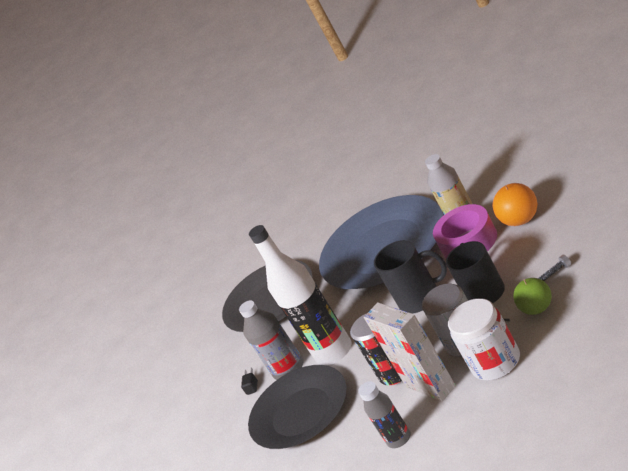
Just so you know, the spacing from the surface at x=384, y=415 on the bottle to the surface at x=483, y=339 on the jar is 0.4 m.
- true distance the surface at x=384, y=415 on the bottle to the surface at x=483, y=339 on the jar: 0.4 m
